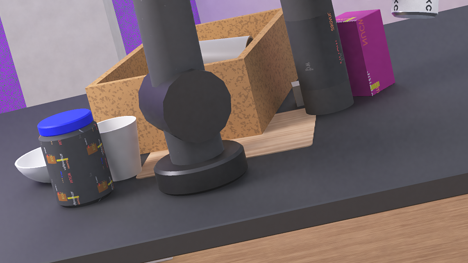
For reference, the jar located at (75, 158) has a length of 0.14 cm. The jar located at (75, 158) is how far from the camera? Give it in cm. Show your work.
0.14 cm can't be right, so I'll go by the picture.
Real size ~ 13.6 cm
Edges: (62, 112), (88, 204)
Size in pixels = sqrt((88 - 62)**2 + (204 - 112)**2) = 96 px
Focal length ~ 1080 px
Distance from the camera = focal length * real size / size in pixels = 1080 * 13.6 / 96 = 153.0 cm
